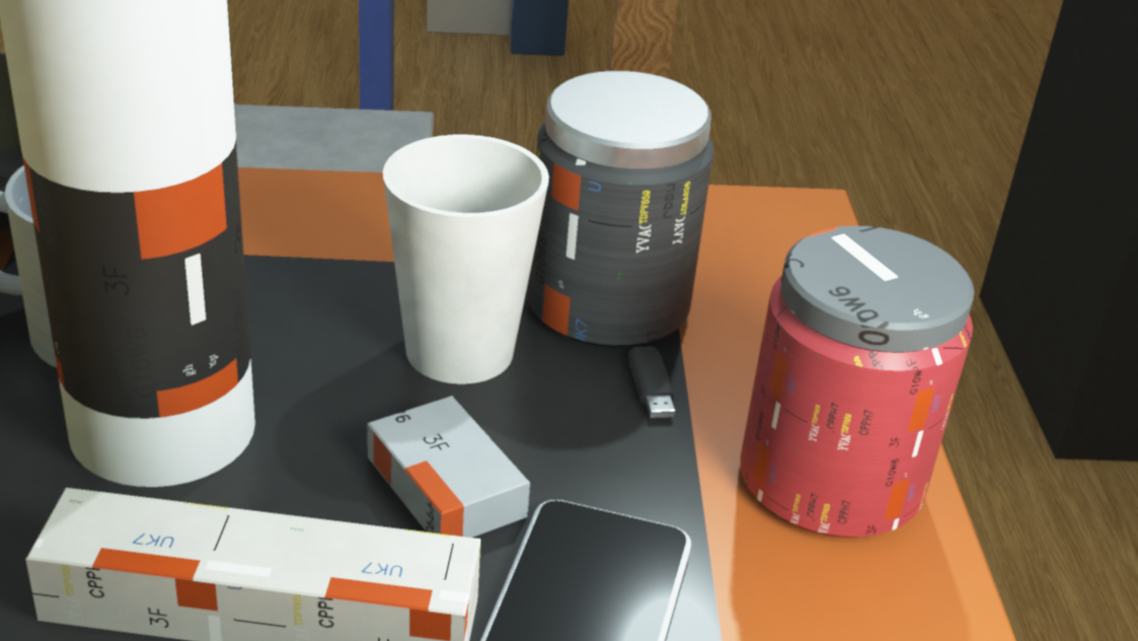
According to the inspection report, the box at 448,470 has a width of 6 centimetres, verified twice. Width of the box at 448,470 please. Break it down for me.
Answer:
Real span = 6.0 cm (your figure)
No estimate is needed, so the answer is 6.0 cm.
